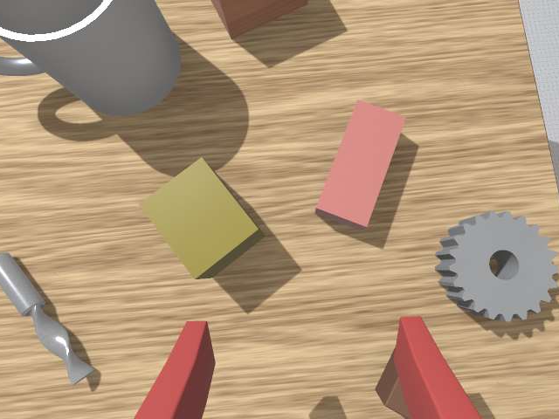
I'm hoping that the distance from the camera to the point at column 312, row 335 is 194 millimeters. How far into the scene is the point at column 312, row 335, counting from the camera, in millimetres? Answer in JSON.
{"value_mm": 206}
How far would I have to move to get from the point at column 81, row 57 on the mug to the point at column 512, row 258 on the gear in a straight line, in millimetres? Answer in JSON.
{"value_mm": 234}
